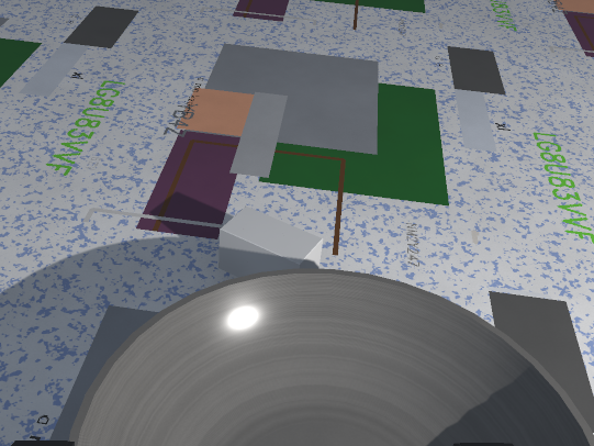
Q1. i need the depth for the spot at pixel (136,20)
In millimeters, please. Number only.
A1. 583

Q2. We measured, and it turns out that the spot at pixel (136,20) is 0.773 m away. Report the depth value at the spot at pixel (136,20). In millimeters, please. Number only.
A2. 773

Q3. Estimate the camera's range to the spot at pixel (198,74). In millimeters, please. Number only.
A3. 684

